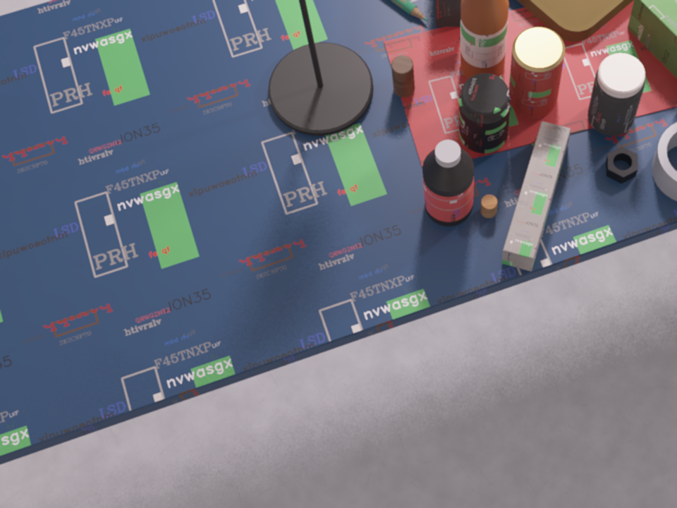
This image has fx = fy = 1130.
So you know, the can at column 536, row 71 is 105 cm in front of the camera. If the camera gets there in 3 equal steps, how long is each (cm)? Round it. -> 35 cm.
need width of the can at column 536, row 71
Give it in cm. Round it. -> 5 cm.
